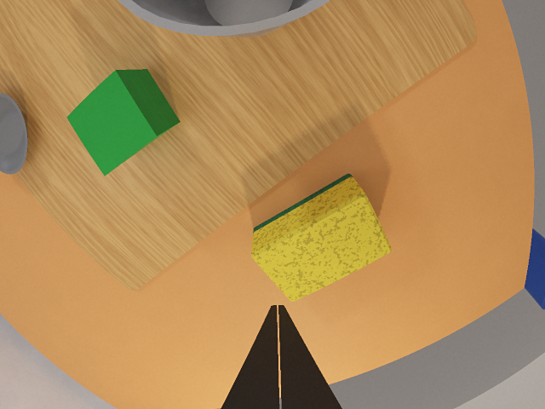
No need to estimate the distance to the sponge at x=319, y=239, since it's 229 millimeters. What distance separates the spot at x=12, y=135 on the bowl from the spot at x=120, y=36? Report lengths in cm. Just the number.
17.7
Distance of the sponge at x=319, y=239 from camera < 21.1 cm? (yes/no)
No.
